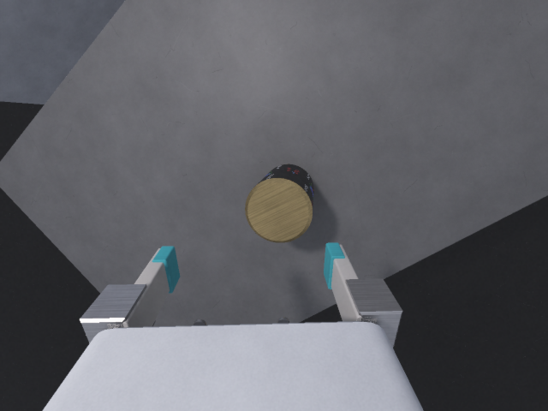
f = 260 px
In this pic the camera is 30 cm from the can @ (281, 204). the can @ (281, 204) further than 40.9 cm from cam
no
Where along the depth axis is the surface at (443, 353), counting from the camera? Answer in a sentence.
Seen from the camera, the surface at (443, 353) lies at a depth of 125.6 cm.
